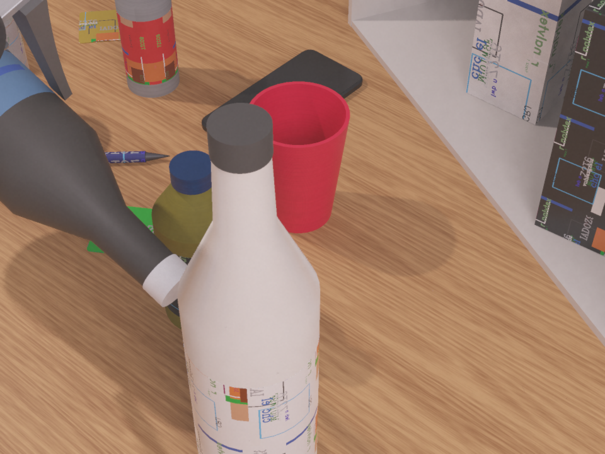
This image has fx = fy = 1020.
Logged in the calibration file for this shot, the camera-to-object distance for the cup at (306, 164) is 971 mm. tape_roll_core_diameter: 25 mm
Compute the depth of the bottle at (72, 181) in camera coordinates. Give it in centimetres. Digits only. 81.2
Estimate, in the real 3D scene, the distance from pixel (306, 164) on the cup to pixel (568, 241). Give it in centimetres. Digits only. 28.4
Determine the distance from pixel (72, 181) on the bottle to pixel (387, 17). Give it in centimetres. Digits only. 62.4
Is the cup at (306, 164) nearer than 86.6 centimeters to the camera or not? No
